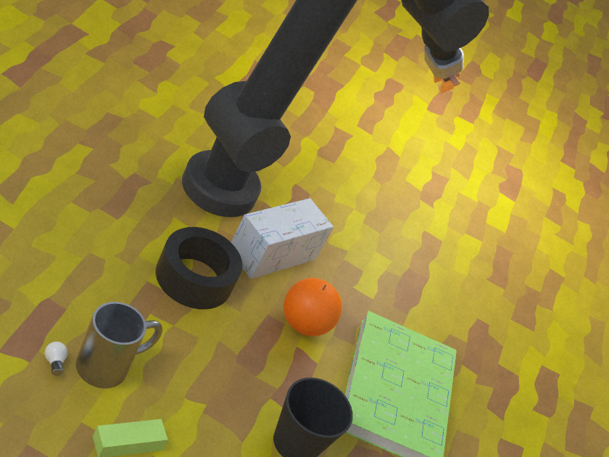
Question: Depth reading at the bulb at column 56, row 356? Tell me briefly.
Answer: I'd estimate 1.3 m.

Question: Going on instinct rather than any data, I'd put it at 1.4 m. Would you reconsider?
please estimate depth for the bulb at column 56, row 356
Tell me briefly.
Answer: The bulb at column 56, row 356 sits about 1.3 m away.

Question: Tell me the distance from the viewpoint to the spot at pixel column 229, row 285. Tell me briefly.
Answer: Maybe 1.4 m.

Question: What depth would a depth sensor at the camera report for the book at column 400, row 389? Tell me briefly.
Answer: The book at column 400, row 389 sits about 1.5 m away.

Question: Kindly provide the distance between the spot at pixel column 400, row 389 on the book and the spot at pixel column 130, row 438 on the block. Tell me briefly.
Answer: roughly 0.4 m

